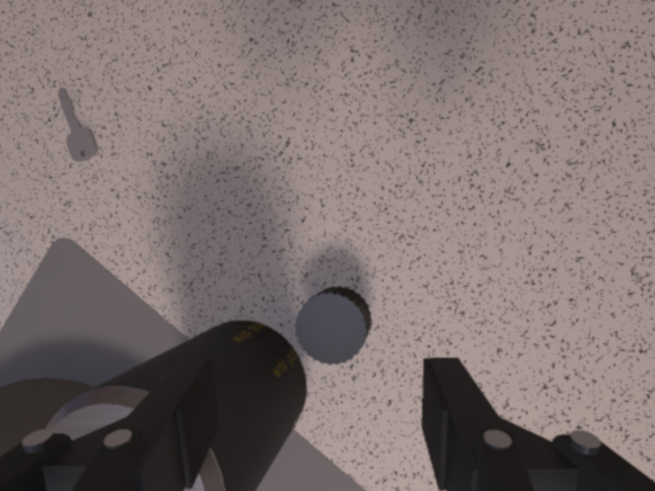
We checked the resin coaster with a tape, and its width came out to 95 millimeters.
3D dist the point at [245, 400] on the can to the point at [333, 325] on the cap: 59 millimeters
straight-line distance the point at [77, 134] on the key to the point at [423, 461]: 280 millimeters
